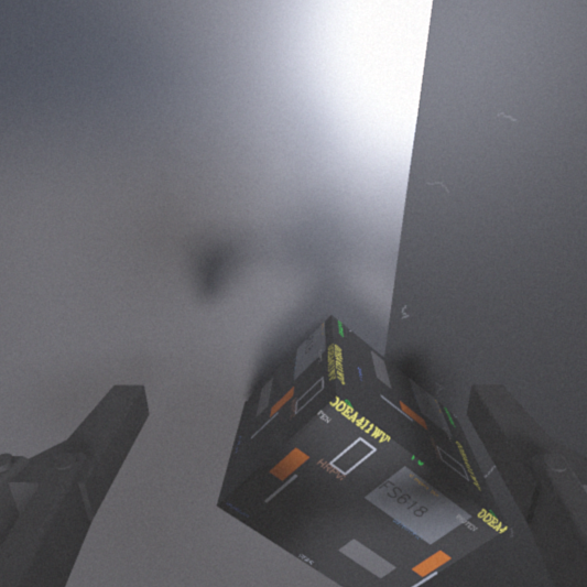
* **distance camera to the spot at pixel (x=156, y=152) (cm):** 15
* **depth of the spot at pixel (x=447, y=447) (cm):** 15
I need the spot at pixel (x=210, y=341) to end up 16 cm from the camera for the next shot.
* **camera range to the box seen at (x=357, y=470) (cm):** 12
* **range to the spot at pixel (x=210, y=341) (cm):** 18
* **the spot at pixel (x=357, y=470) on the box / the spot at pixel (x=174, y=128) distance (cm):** 13
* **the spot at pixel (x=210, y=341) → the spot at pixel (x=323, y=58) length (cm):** 11
